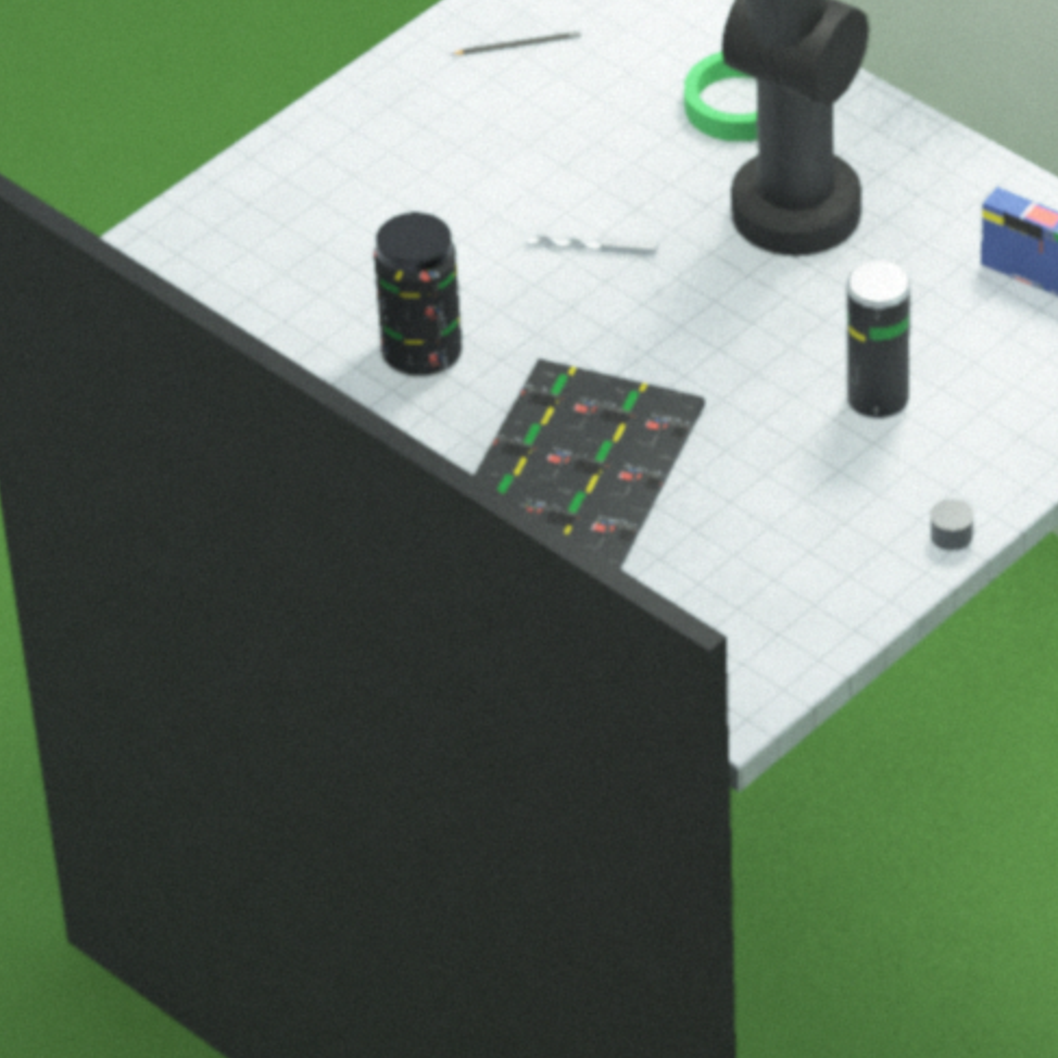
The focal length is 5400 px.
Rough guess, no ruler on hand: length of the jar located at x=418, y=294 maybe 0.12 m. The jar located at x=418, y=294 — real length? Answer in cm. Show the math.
Depth ≈ 445.6 cm
Edge pixels: (411, 211), (423, 376)
Size in pixels = √((423 - 411)² + (376 - 211)²) = 165 px
Real size = depth × size in pixels / focal length = 445.6 × 165 / 5400 = 13.6 cm
